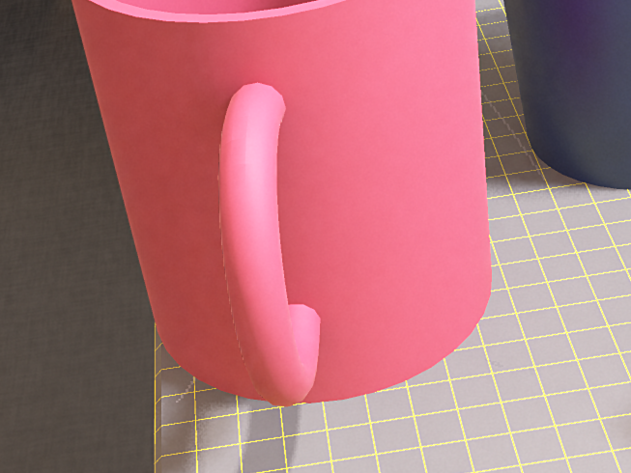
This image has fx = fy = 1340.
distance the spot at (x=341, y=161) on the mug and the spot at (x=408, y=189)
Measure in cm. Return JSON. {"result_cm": 1.8}
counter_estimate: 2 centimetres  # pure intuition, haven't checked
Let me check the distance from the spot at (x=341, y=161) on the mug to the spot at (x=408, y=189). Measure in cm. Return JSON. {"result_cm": 1.8}
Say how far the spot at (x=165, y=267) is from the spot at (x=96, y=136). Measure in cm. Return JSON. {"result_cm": 139.5}
